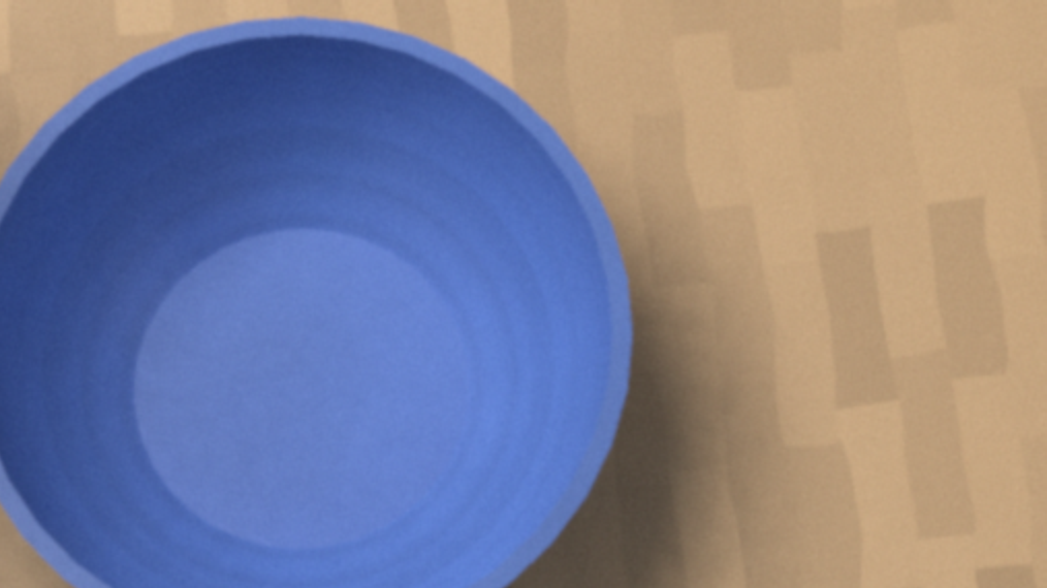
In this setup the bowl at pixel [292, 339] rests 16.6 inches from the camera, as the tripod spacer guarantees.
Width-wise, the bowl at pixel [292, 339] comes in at 3.2 inches.
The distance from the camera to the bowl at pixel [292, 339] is 16.6 inches.
